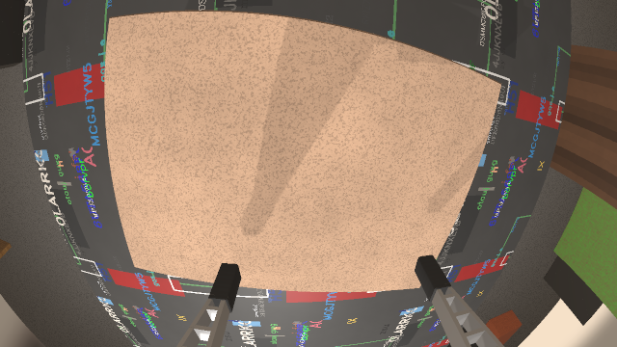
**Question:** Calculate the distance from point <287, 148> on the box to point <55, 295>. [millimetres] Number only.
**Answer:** 2675

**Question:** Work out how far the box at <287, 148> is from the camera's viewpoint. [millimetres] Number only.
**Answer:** 114

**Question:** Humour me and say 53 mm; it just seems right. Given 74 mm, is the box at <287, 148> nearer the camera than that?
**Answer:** No.

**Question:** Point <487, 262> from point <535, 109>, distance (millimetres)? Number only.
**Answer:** 240

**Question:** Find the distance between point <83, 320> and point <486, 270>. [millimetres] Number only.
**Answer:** 2786

